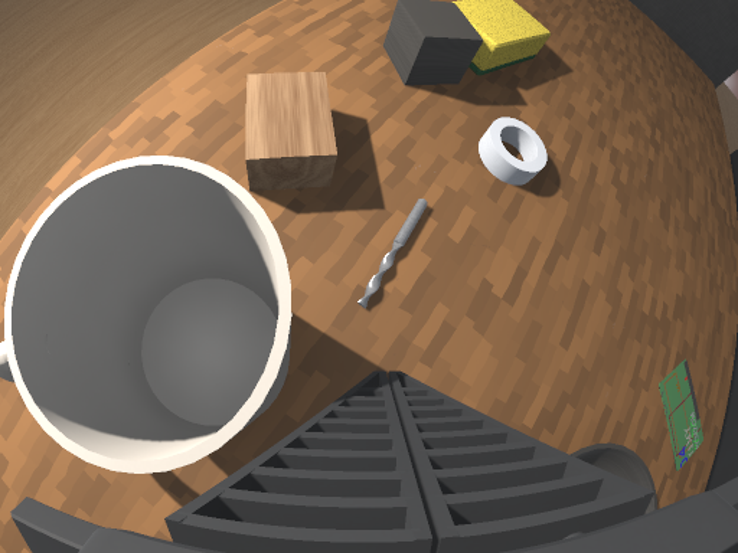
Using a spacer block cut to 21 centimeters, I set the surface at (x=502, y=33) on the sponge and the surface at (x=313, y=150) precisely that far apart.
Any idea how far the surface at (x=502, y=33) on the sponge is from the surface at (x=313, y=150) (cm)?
21 centimeters.
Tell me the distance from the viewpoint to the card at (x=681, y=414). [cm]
23.1 centimeters.
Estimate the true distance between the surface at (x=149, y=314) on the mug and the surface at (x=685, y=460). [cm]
41.5 centimeters.
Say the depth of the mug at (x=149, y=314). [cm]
17.2 centimeters.
